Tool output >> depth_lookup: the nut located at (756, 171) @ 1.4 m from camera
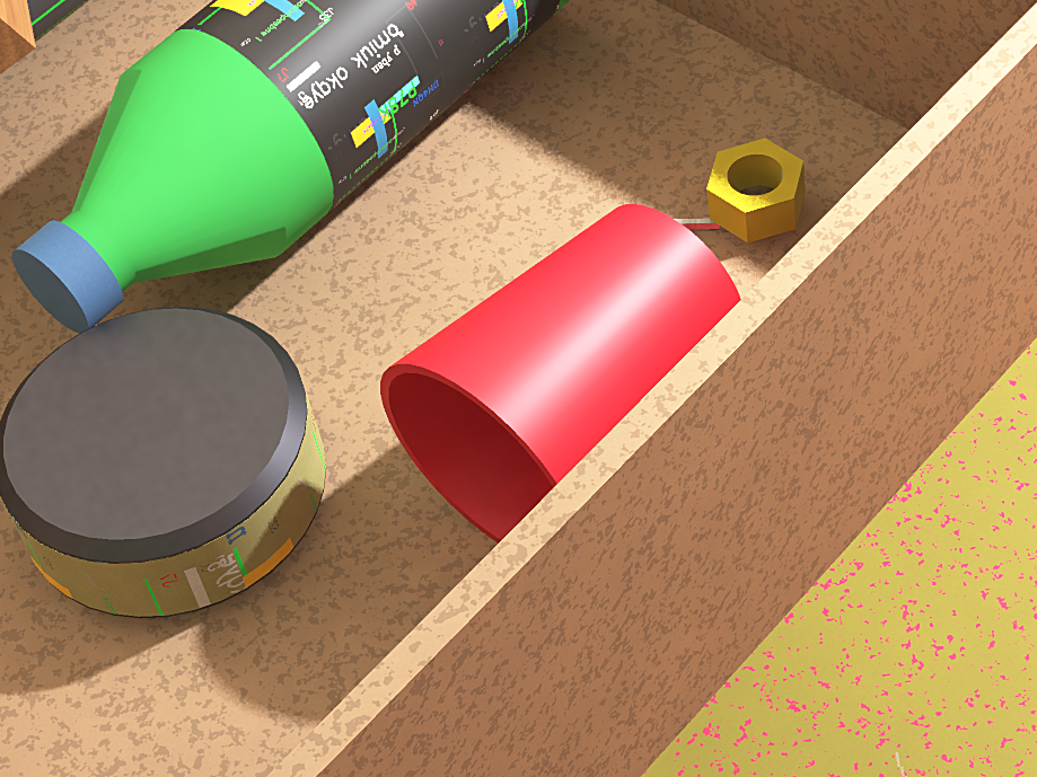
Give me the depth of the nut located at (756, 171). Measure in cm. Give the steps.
Depth = 140.0 cm (as stated)
Answer: 140.0 cm
